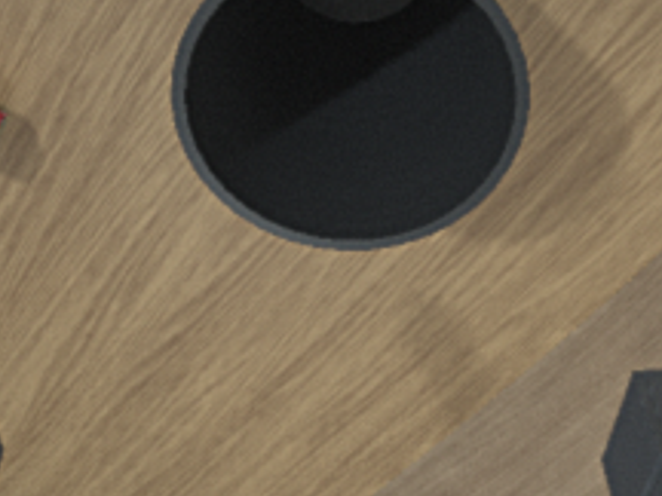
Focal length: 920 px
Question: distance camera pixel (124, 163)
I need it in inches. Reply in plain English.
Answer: The camera is separated from pixel (124, 163) by 12.8 in.

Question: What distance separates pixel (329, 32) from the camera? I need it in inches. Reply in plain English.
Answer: Seen from the camera, pixel (329, 32) lies at a depth of 10.9 in.

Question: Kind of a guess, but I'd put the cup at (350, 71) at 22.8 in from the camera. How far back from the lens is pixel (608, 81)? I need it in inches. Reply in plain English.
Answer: The distance from the camera to pixel (608, 81) is 11.7 in.

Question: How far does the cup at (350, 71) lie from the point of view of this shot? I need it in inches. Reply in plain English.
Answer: In camera coordinates, the cup at (350, 71) has a depth of 10.4 in.

